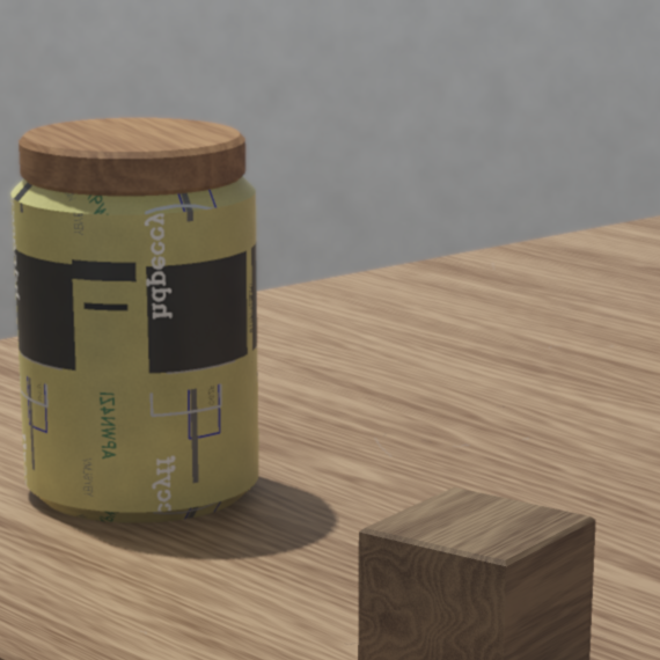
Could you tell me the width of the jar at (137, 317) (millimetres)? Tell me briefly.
Probably around 83 mm.
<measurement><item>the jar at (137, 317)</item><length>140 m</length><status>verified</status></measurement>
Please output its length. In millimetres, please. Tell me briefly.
About 144 mm, going by the photo. Is 140 m a typo?
